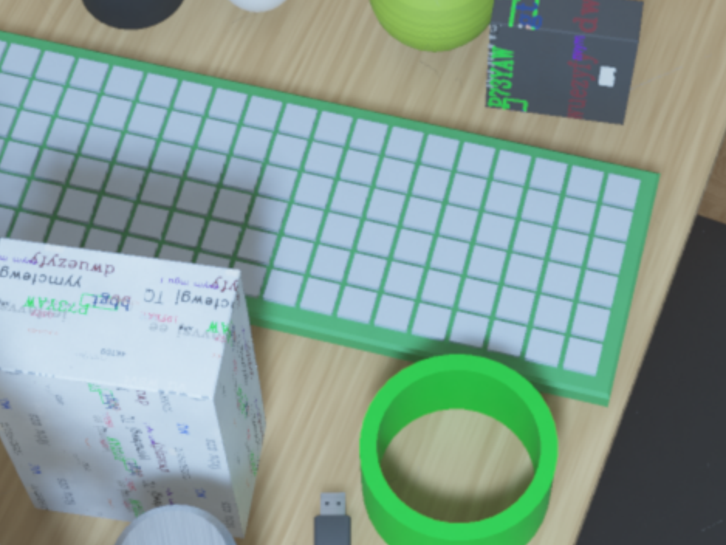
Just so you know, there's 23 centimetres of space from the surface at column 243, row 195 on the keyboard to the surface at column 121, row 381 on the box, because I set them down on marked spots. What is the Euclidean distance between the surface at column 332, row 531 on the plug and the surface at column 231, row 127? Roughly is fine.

Approximately 22 centimetres

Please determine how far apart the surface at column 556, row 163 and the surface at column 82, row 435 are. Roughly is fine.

Approximately 30 centimetres

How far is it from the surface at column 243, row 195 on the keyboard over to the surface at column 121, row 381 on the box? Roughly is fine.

23 centimetres

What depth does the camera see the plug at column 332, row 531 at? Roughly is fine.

Approximately 94 centimetres

